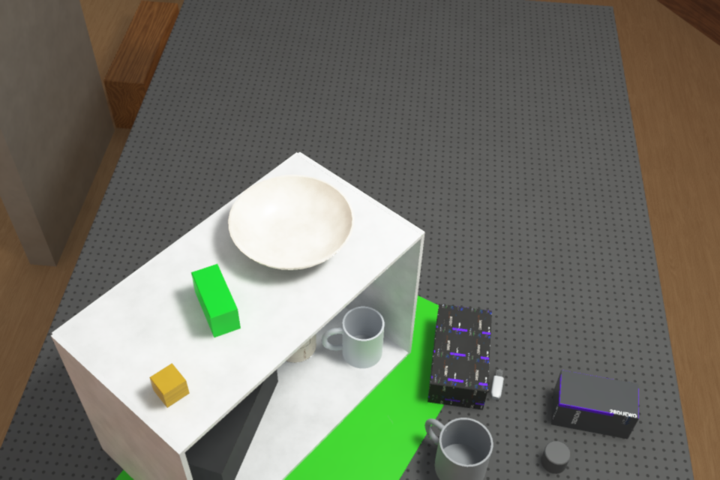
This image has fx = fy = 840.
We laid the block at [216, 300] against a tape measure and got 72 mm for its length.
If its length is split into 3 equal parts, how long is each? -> 24 mm
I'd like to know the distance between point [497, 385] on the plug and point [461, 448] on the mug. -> 105 mm
